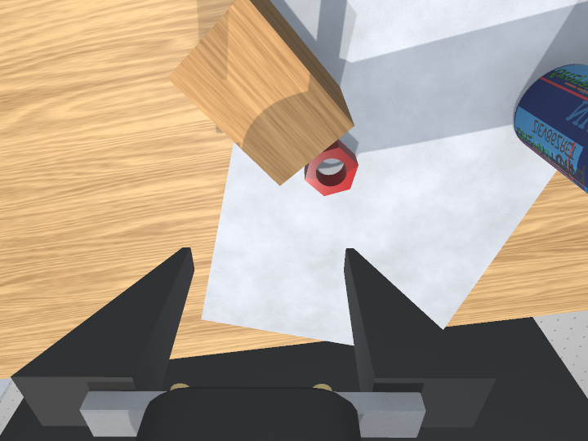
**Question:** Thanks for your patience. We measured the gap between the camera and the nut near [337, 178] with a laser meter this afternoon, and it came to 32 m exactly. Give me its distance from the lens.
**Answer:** It looks closer to 32 centimetres, so I'd double-check that 32 m.

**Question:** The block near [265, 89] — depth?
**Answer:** 21 centimetres

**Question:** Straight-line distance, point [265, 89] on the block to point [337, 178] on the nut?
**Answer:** 13 centimetres

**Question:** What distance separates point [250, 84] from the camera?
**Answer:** 21 centimetres

